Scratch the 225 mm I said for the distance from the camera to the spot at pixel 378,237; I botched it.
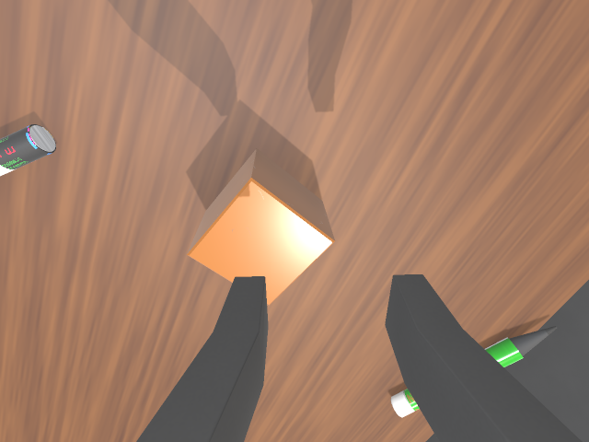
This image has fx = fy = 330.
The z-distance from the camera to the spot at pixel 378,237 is 199 mm.
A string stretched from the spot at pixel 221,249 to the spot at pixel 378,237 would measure 99 mm.
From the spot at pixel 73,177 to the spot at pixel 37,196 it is 24 mm.
